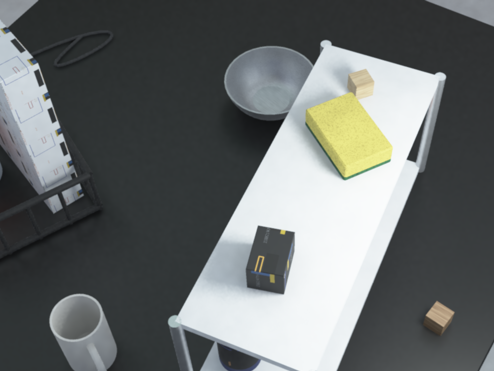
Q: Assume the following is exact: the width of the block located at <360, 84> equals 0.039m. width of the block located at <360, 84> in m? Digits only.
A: 0.039
